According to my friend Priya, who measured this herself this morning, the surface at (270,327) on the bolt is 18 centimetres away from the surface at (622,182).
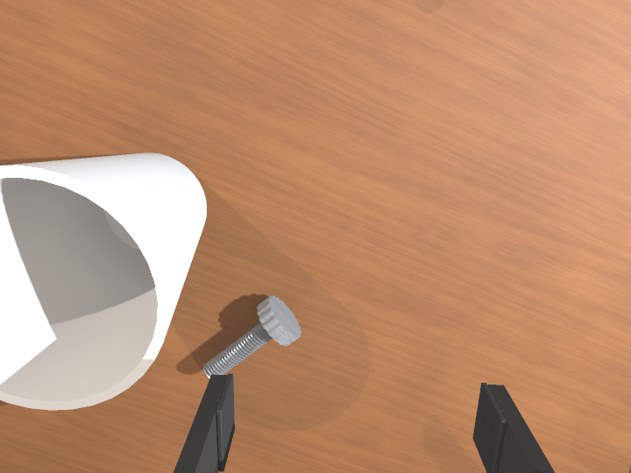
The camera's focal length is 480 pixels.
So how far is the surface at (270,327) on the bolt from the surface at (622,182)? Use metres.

0.18 meters

